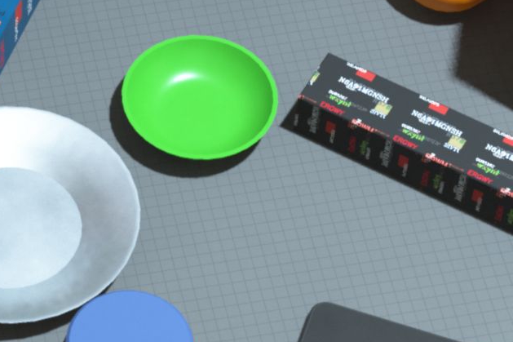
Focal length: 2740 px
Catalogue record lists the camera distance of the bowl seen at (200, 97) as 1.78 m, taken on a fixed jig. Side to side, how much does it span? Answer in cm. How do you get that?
Distance = 178.0 cm (from the question)
Edge pixels: (122, 97), (277, 97)
Size in pixels = 277 - 122 = 155 px
Real size = distance * size in pixels / focal length = 178.0 * 155 / 2740 = 10.1 cm
